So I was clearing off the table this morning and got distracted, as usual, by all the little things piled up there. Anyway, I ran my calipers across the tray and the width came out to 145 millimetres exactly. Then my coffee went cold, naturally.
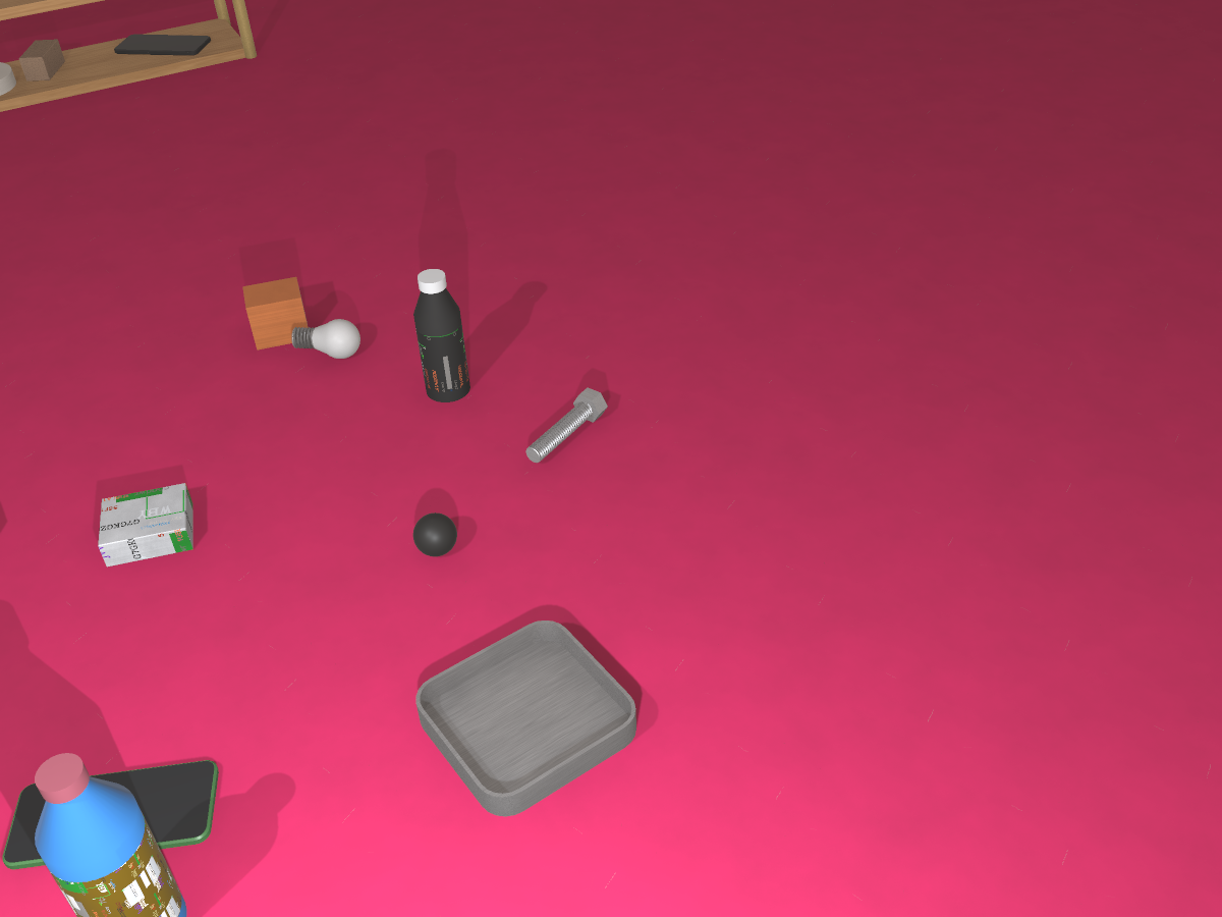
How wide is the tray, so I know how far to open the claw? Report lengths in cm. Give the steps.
Actual size = 14.5 cm (as stated)
Answer: 14.5 cm
